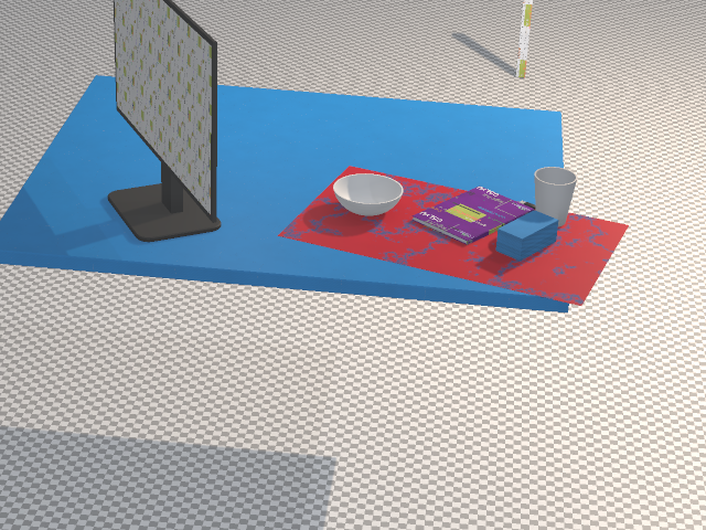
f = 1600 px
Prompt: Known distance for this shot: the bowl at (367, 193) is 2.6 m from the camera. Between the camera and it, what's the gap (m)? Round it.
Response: 2.6

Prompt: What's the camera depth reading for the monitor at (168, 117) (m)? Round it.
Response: 2.4

